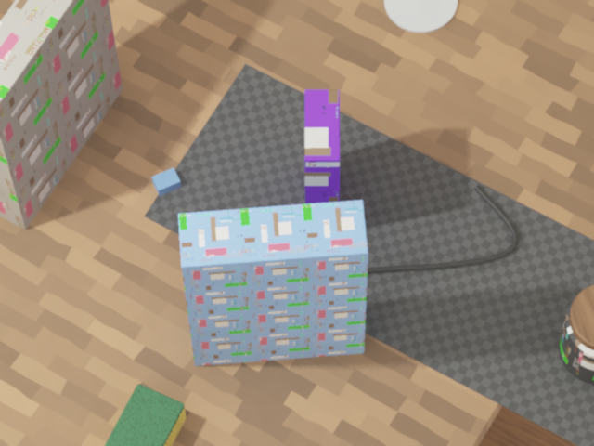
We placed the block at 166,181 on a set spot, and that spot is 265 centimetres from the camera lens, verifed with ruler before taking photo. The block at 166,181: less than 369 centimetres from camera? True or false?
True.
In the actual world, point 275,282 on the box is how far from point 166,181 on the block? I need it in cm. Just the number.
31
